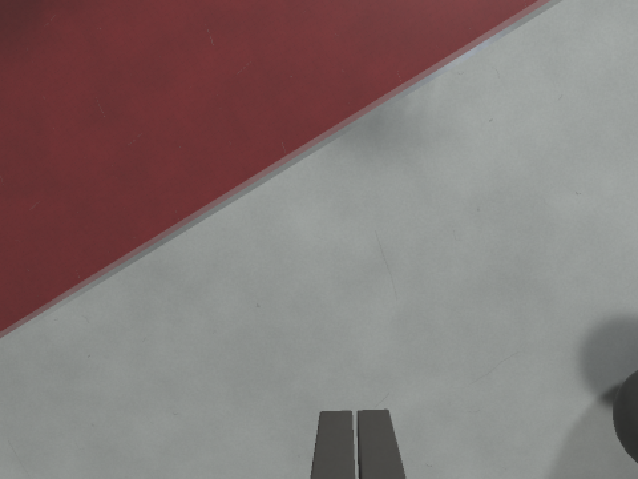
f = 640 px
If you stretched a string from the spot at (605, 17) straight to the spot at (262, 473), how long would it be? The Euclidean distance from the spot at (605, 17) to the spot at (262, 473) measures 23.4 cm.
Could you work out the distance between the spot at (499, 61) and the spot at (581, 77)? The spot at (499, 61) and the spot at (581, 77) are 3.1 cm apart.
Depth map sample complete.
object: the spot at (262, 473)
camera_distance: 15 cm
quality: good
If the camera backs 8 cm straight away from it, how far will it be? It works out to 23 cm.
